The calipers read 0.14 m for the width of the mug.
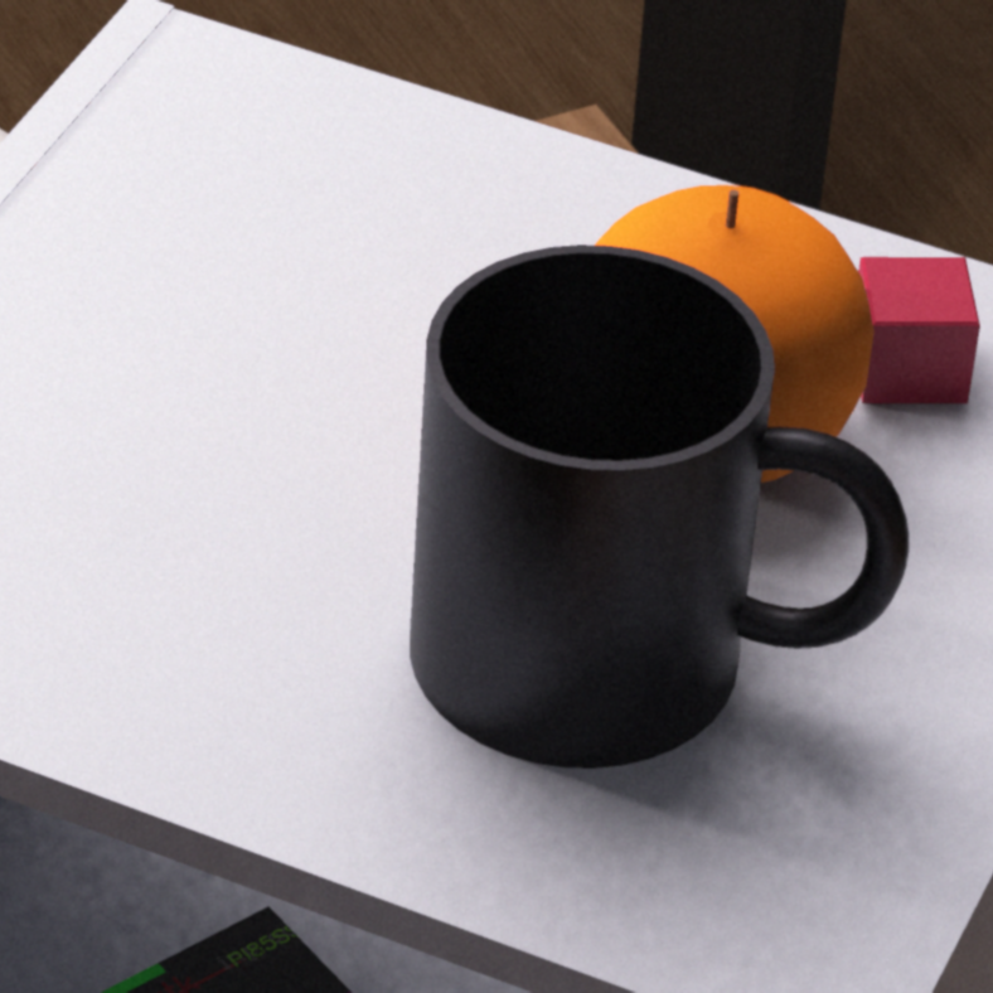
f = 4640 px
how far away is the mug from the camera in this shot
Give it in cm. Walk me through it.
True size = 14.0 cm (your figure)
Edge pixels: (417, 497), (906, 524)
Apparent size = √((906 − 417)² + (524 − 497)²) = 490 px
Distance from the camera = focal length × true size / apparent size = 4640 × 14.0 / 490 = 132.6 cm
